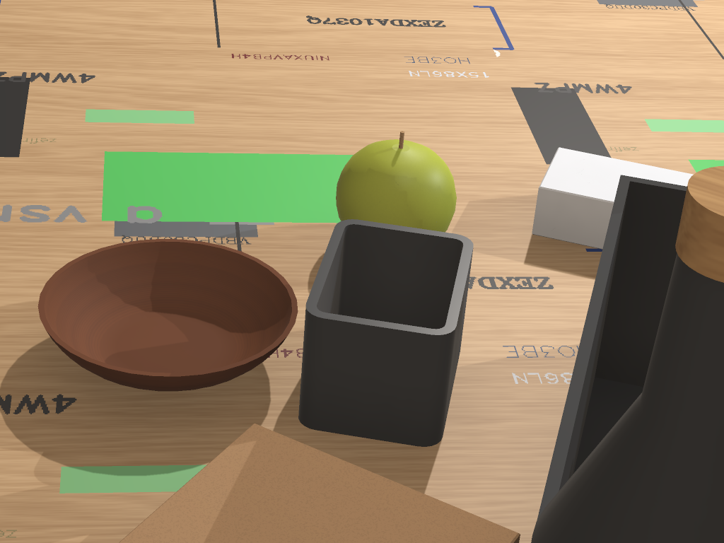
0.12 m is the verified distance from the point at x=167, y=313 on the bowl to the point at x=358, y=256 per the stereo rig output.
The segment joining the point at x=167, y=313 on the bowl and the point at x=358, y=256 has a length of 0.12 m.
